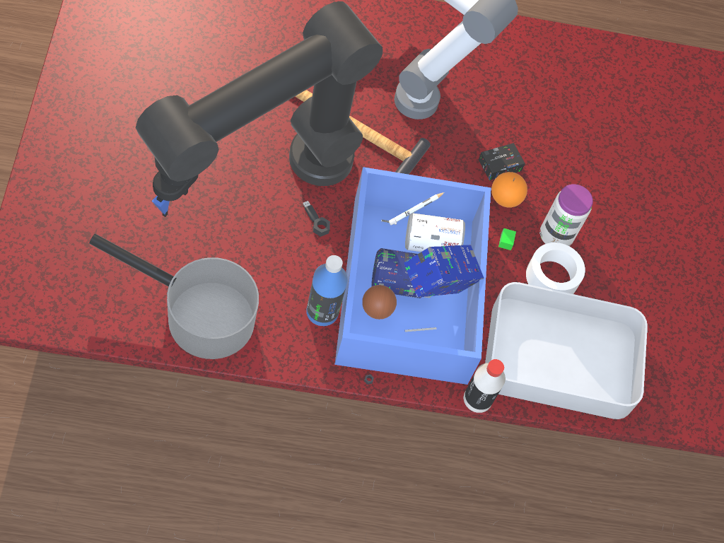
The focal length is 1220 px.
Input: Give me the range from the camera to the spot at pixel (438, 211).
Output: about 2.52 m
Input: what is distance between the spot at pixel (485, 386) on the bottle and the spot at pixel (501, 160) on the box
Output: about 0.57 m
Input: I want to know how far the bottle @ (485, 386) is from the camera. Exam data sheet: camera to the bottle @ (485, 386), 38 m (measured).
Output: About 2.24 m, going by the photo. Is 38 m a typo?
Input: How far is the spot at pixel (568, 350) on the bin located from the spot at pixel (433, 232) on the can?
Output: about 0.36 m
